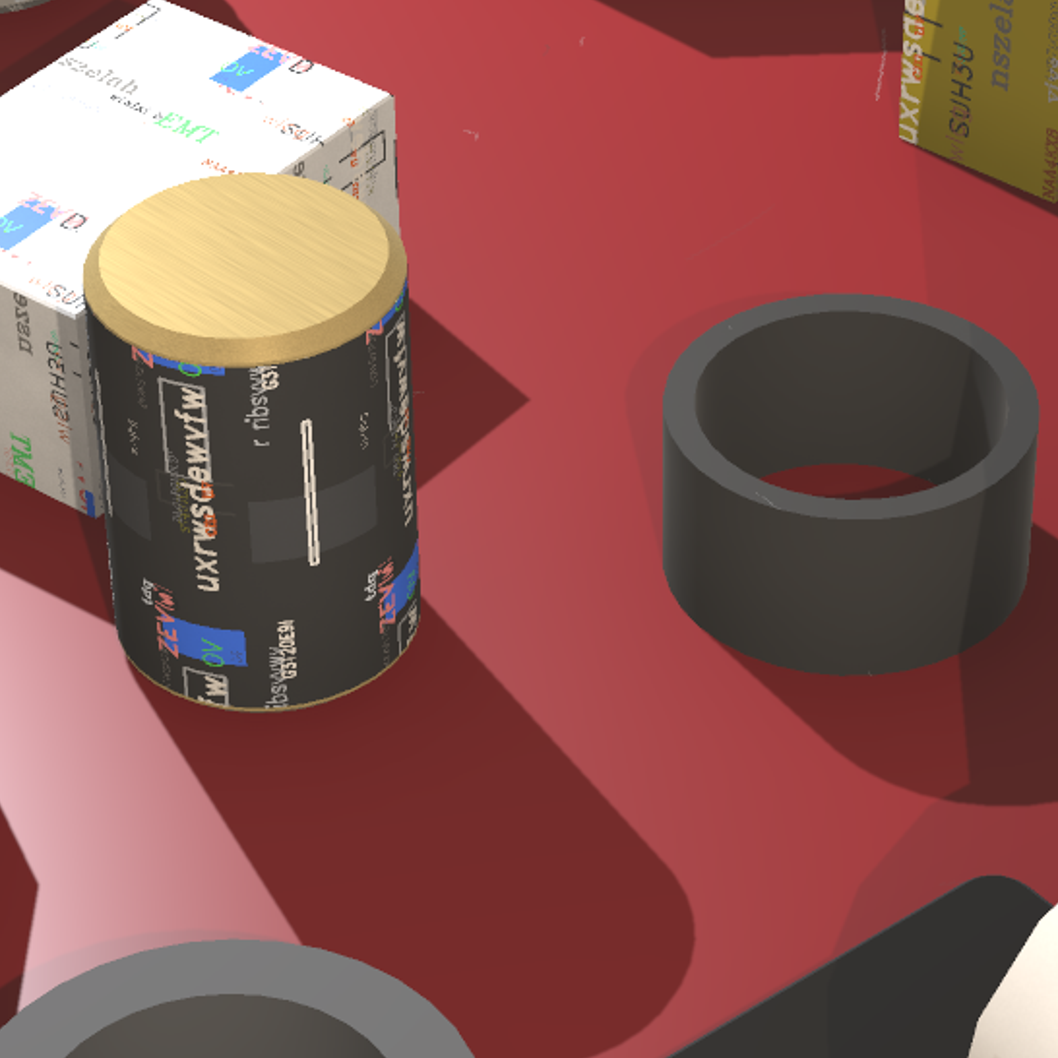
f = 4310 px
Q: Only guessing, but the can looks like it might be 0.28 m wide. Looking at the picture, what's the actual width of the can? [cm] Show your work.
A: Distance ≈ 99.6 cm
Edges: (99, 458), (413, 427)
Size in pixels = √((413 − 99)² + (458 − 427)²) = 316 px
True size = distance × size in pixels ÷ focal length = 99.6 × 316 ÷ 4310 = 7.3 cm
